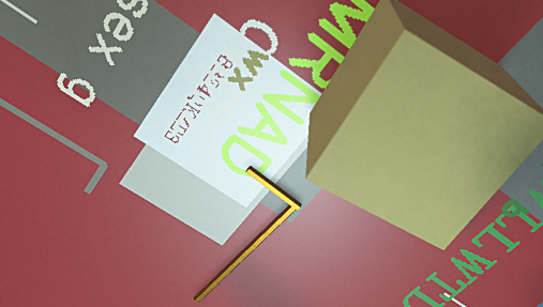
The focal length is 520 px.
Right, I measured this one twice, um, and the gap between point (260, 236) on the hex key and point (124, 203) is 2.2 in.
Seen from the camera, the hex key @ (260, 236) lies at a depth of 8.3 in.
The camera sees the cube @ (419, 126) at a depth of 5.4 in.
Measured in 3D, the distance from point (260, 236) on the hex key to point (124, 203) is 2.2 in.
